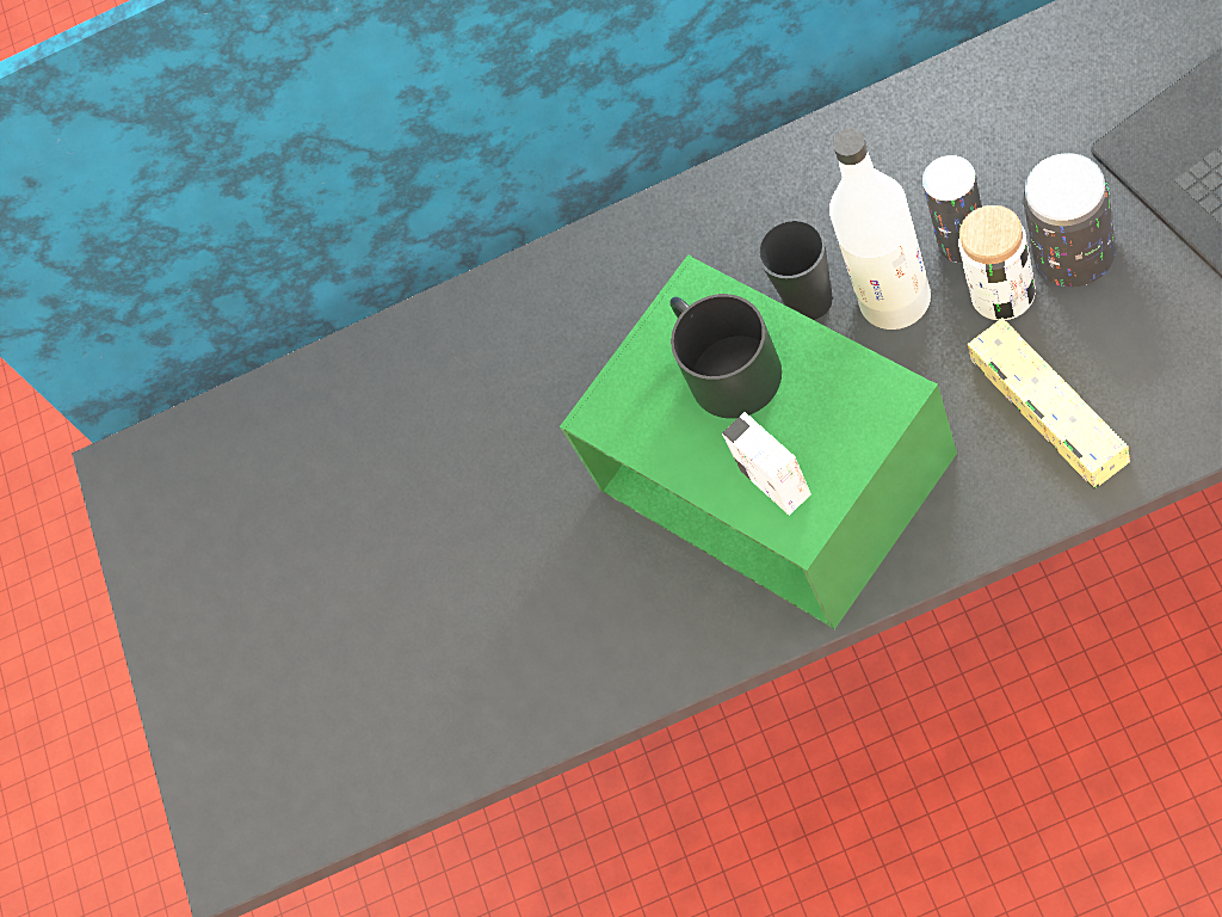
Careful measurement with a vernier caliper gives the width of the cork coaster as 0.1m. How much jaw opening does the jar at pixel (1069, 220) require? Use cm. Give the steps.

Distance: about 220.3 cm
Endpoints: (1027, 224), (1111, 215)
Span in pixels = sqrt((1111 - 1027)^2 + (224 - 215)^2) = 84 px
Focal length: about 2220 px
Physical span = distance * span in pixels / focal length = 220.3 * 84 / 2220 = 8.3 cm
